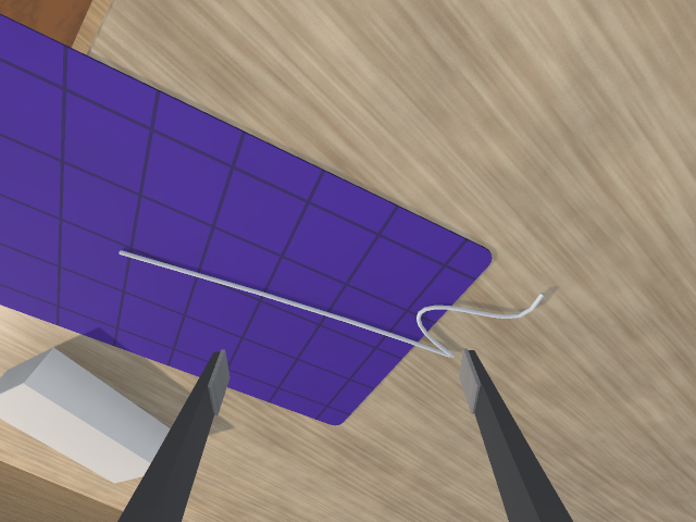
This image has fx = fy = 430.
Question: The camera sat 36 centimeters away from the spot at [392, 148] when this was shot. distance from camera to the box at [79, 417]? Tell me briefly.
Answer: 59.2 centimeters from the camera.

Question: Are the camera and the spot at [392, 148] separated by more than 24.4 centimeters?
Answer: Yes.

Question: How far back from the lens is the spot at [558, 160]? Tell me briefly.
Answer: It's 35 centimeters away.

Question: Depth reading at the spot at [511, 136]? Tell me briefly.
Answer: 34.2 centimeters.

